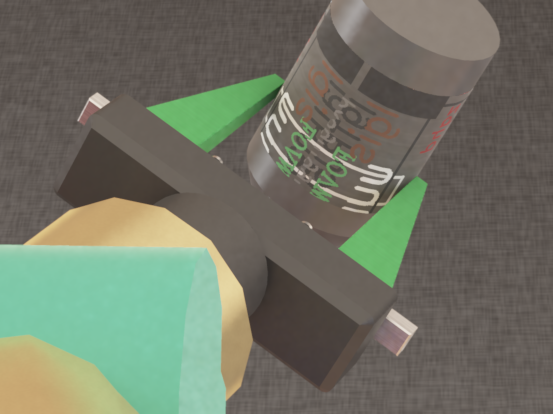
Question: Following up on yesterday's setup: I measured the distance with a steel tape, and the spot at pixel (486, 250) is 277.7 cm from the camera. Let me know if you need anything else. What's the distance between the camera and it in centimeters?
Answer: Depth: 277.7 cm.

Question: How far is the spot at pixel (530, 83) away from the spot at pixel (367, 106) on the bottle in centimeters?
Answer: Straight line: 232.3 cm.

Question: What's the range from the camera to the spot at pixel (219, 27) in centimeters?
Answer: The camera is 321.6 cm from the spot at pixel (219, 27).

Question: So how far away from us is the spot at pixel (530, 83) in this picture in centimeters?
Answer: The depth is 306.3 cm.

